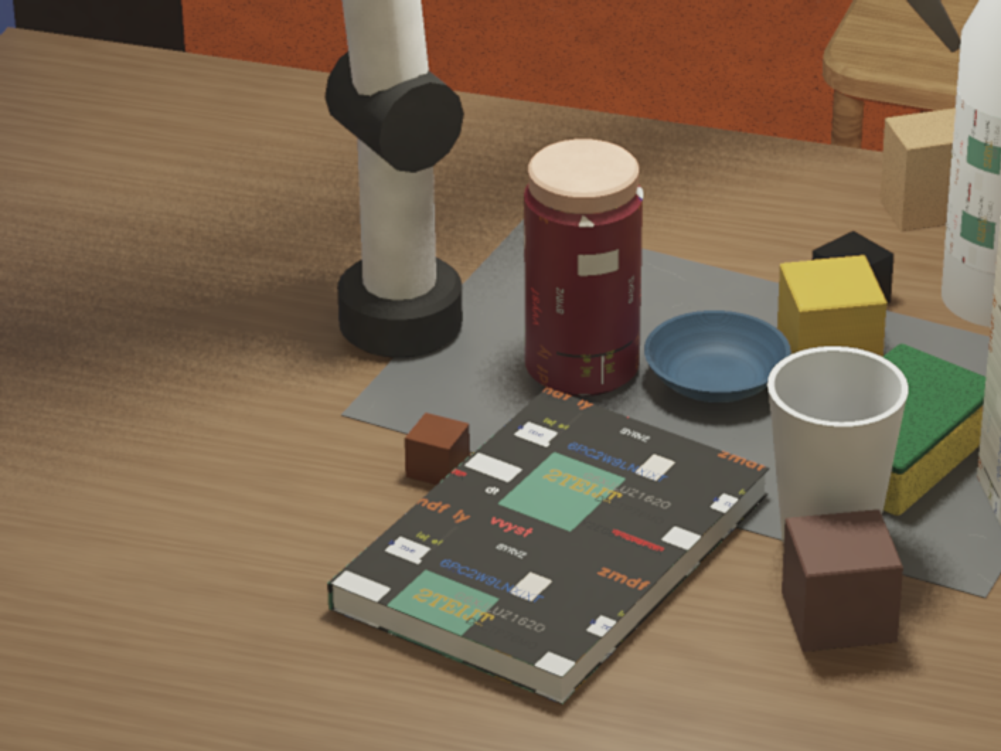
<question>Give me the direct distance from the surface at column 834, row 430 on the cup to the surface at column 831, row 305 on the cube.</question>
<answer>About 0.21 meters</answer>
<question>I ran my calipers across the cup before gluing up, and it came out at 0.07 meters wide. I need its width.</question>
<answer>0.07 meters</answer>
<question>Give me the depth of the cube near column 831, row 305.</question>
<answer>About 2.1 meters</answer>
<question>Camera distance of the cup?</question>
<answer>About 1.9 meters</answer>
